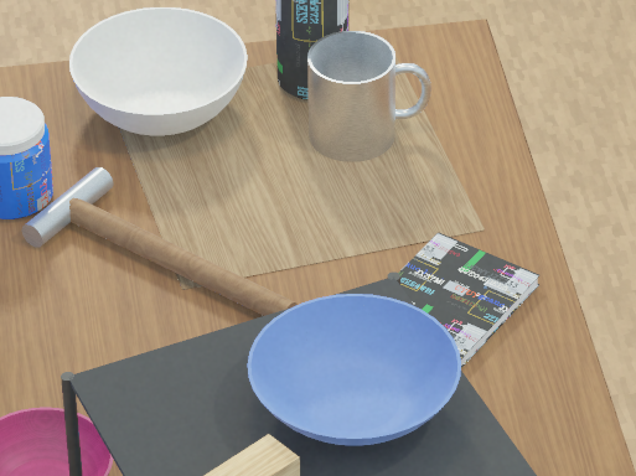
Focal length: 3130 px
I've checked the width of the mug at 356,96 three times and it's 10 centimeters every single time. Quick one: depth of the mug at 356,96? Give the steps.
Actual size = 10.0 cm (given)
Opposite edges: (309, 96), (429, 96)
Apparent size = 429 - 309 = 120 px
Distance from the camera = focal length * actual size / apparent size = 3130 * 10.0 / 120 = 260.8 cm
